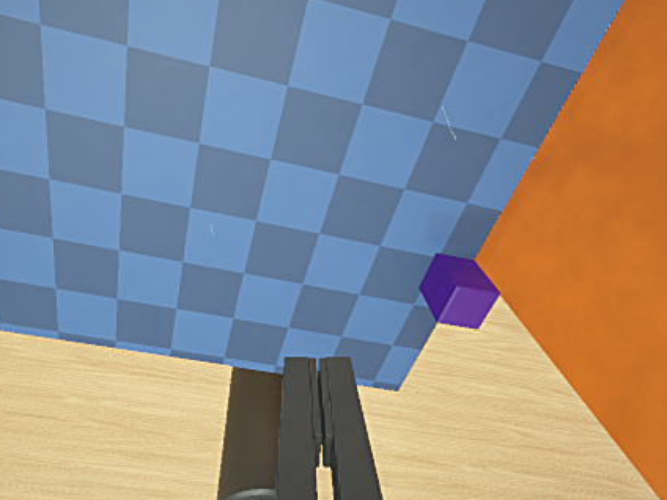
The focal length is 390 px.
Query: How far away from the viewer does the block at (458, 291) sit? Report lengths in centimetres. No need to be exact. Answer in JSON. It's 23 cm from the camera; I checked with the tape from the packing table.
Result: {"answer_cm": 23}
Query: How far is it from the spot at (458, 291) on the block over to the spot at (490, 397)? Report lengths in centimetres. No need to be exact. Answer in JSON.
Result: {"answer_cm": 133}
